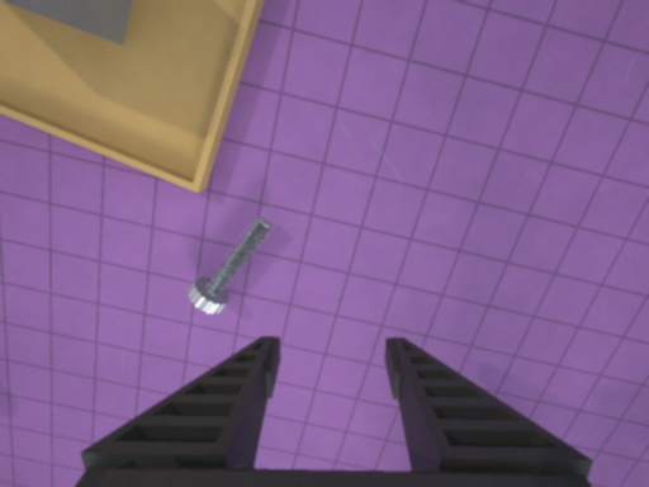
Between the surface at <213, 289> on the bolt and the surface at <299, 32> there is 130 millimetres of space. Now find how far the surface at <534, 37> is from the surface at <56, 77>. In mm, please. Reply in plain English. It comes to 218 millimetres.
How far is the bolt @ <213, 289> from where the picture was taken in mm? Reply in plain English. 187 millimetres.
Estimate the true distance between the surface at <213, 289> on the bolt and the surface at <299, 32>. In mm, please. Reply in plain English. It's 130 millimetres, as stated.
